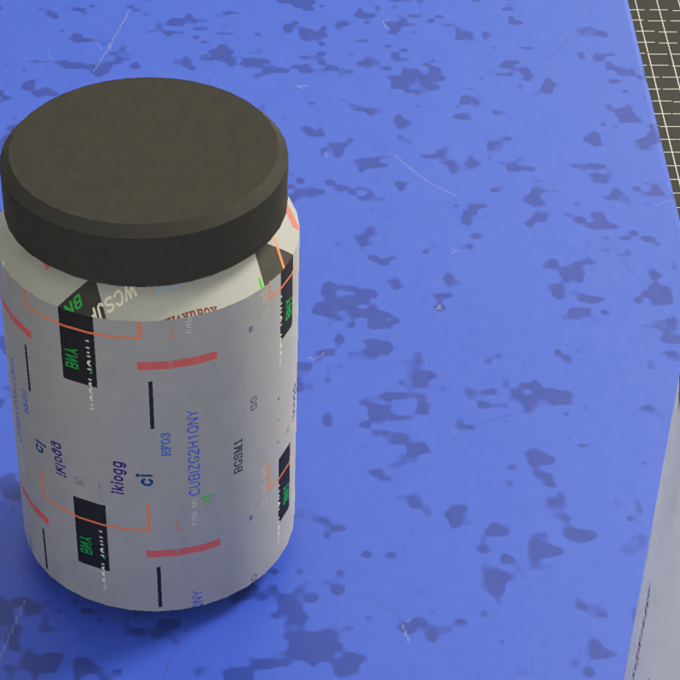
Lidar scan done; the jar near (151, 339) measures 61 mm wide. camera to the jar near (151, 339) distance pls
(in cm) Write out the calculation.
Actual span ≈ 6.1 cm (as stated)
Edges: (5, 341), (297, 346)
Apparent span = sqrt((297 - 5)^2 + (346 - 341)^2) = 292 px
Focal length ≈ 1910 px
Depth = focal length * actual span / apparent span = 1910 * 6.1 / 292 = 39.9 cm
